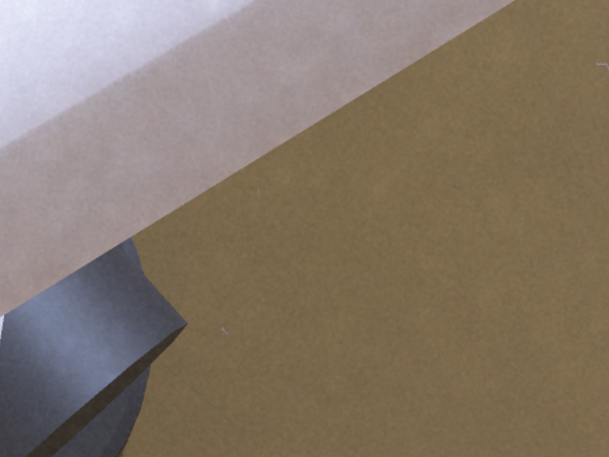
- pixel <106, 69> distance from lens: 414 millimetres
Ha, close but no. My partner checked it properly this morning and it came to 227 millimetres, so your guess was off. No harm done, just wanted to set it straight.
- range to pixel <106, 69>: 227 millimetres
